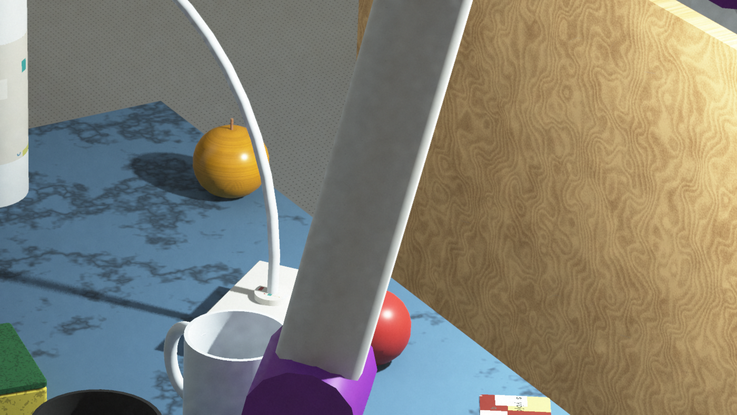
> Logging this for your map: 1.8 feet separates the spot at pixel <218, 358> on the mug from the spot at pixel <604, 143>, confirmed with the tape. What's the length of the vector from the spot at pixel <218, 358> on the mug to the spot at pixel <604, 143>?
1.8 feet
